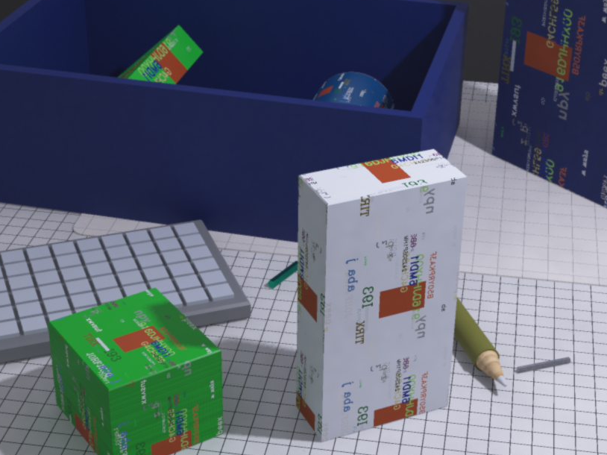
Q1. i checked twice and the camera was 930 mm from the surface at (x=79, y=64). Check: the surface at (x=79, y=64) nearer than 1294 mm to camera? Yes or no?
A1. yes

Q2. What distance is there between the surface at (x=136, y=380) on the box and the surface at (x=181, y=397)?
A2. 27 mm

